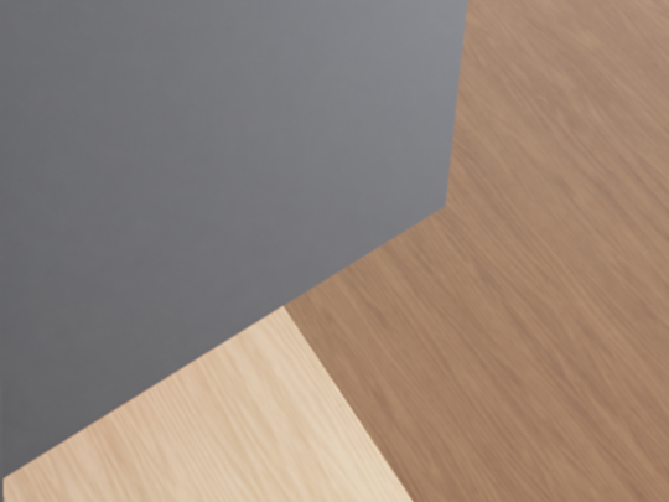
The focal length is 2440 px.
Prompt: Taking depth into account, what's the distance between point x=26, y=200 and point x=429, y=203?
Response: Around 22.5 centimetres.

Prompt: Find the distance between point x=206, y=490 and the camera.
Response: Around 96.1 centimetres.

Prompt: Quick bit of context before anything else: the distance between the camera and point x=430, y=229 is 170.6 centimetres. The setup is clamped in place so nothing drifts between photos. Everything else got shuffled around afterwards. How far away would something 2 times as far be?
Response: 341.2 centimetres.

